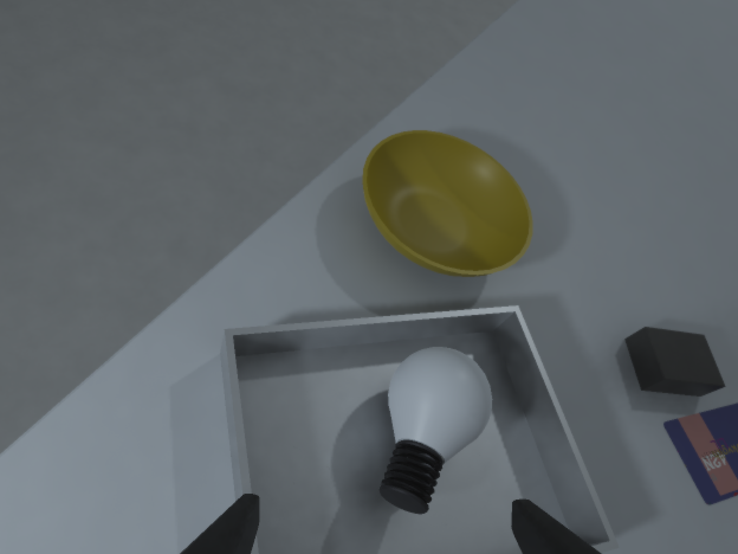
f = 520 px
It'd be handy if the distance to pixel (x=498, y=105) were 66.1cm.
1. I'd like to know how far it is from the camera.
Depth: 50.5cm.
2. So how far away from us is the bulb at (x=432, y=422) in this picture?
The bulb at (x=432, y=422) sits about 25.7cm away.
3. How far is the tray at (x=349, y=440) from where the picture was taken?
Roughly 28.7cm.
